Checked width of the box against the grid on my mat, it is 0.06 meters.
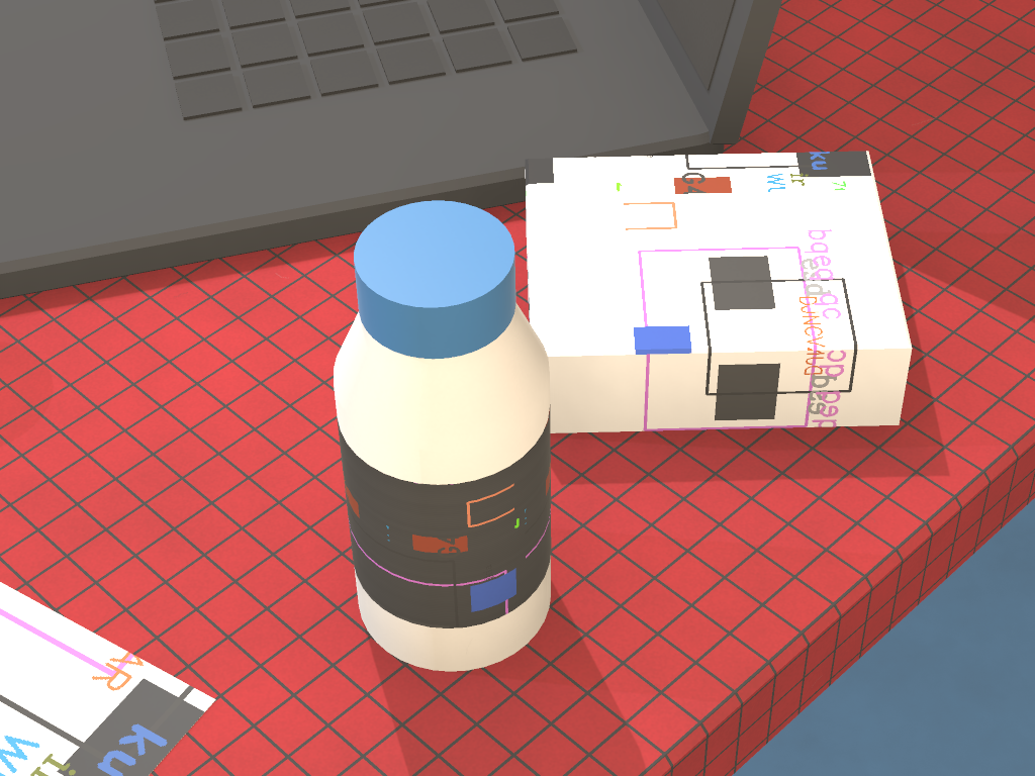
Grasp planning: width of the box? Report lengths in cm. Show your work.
Physical size ~ 6.0 cm (given)
There's nothing to calculate: the width is 6.0 cm.
